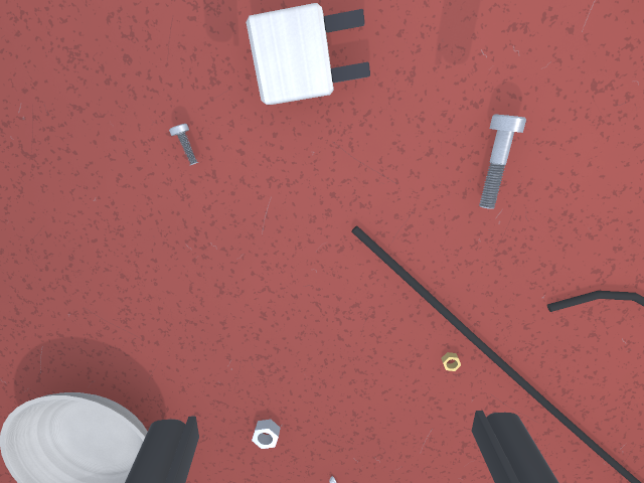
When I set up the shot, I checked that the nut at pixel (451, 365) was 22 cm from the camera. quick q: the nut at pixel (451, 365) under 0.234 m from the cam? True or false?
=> true
